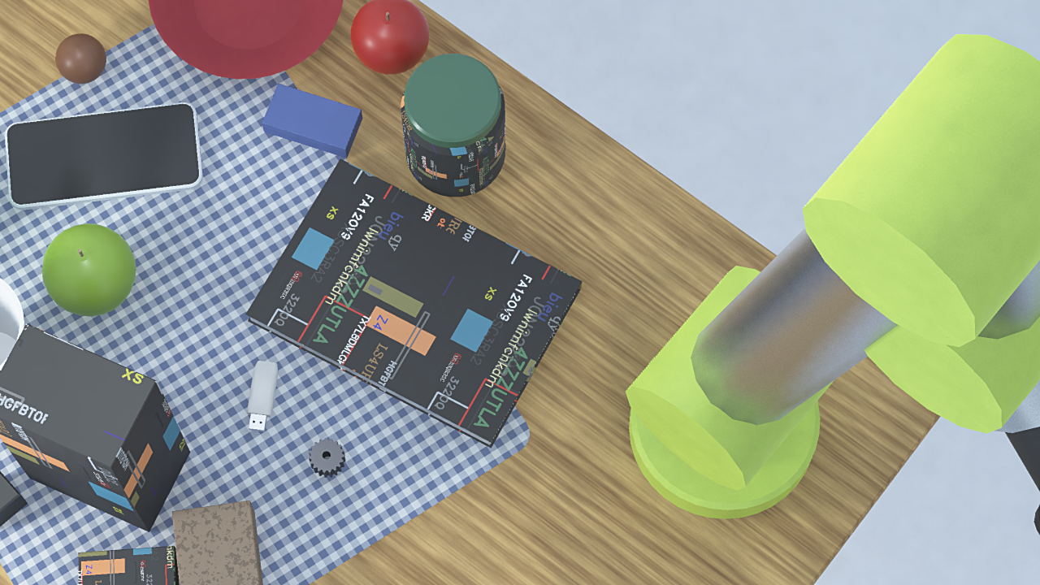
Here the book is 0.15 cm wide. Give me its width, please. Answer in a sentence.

Roughly 0.15 m. The 0.15 cm figure must have the wrong number or unit.

